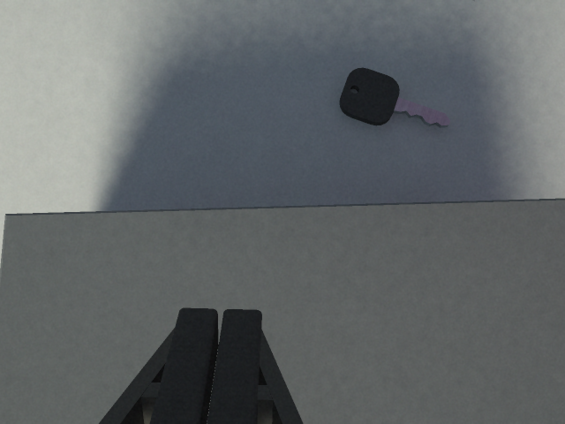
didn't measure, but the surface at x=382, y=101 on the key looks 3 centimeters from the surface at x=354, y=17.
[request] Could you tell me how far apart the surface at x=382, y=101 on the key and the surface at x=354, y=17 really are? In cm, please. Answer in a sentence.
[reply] In the real scene, the surface at x=382, y=101 on the key and the surface at x=354, y=17 are separated by 4.7 cm, point to point.
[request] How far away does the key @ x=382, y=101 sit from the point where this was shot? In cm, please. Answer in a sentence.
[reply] The depth of the key @ x=382, y=101 is 25.3 cm.
